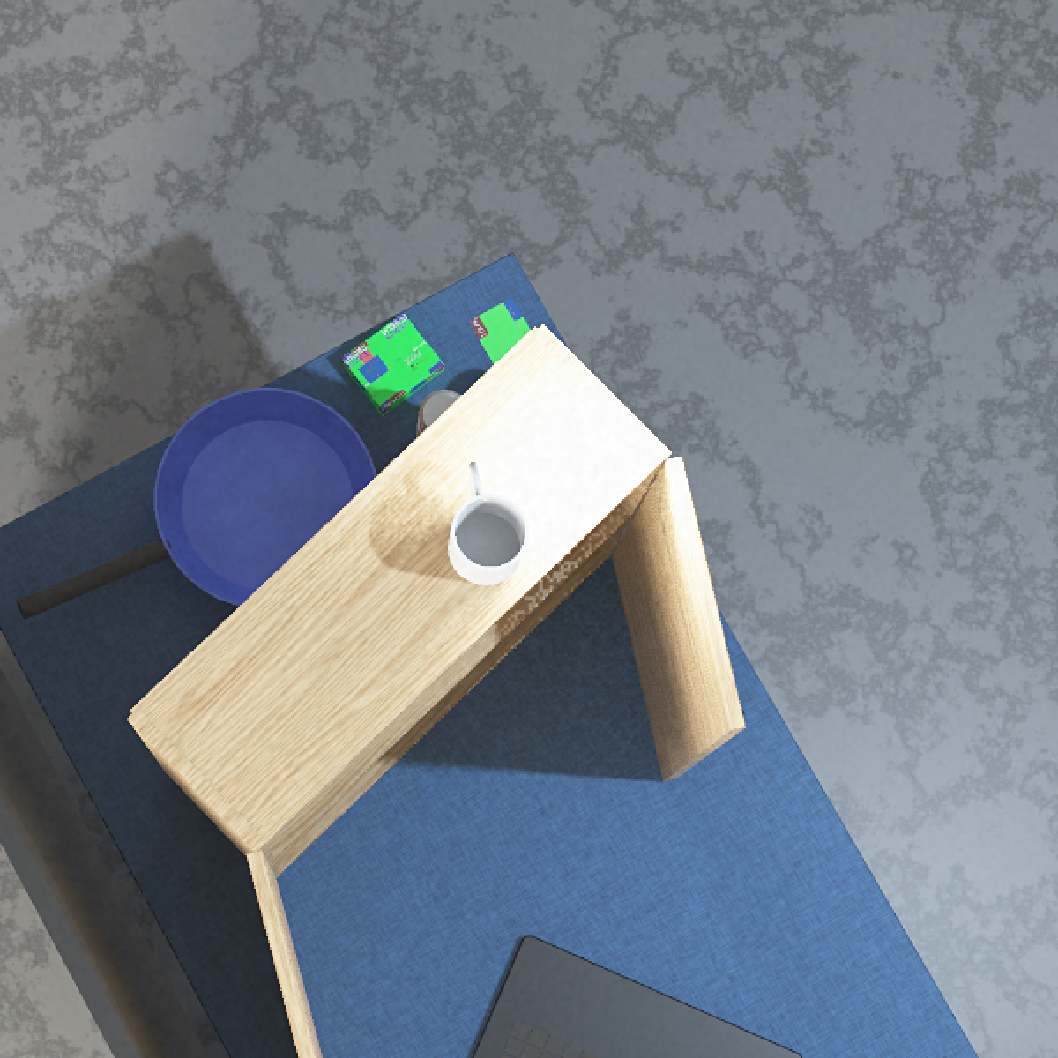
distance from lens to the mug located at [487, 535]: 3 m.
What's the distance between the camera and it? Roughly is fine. 3 m.
